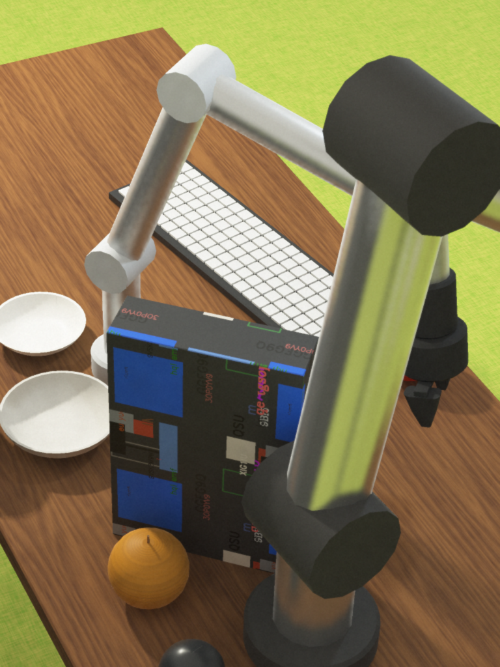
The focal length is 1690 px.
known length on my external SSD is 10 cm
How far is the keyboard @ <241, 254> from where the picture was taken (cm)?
Maybe 214 cm.
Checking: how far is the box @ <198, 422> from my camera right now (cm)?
Roughly 165 cm from the viewpoint.
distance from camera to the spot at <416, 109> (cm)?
131 cm or so.
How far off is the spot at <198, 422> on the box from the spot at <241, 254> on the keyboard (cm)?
Close to 53 cm.
